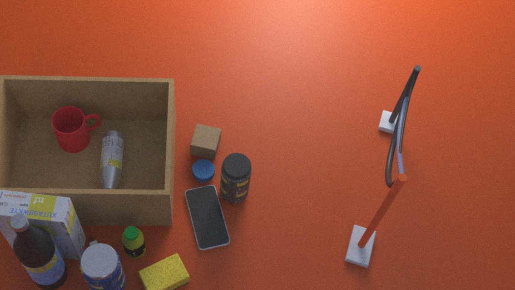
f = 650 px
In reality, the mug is 0.1 m wide.
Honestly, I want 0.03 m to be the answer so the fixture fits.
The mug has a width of 0.1 m.
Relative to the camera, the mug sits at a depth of 1.63 m.
